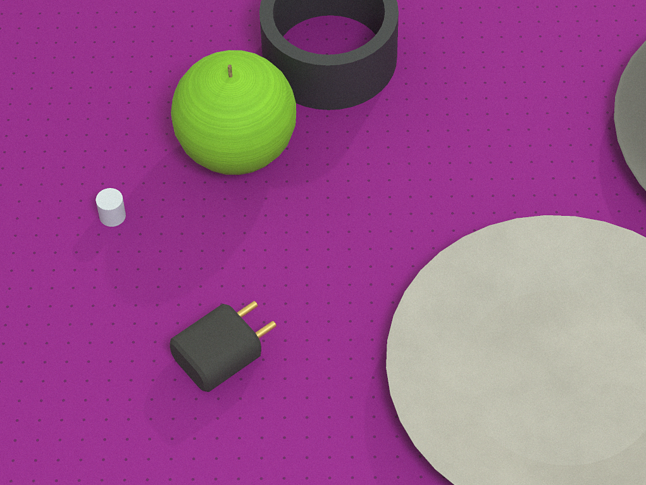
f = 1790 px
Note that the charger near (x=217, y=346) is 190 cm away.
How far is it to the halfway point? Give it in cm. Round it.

95

